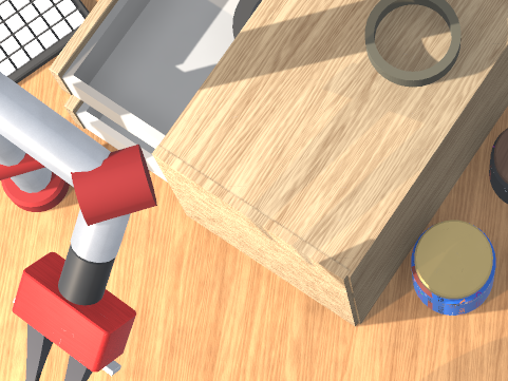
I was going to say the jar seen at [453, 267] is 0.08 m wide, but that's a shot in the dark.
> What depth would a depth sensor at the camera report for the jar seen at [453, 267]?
The camera depth at the jar seen at [453, 267] is 2.15 m.
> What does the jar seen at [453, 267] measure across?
The physical width of the jar seen at [453, 267] comes out to 0.09 m.
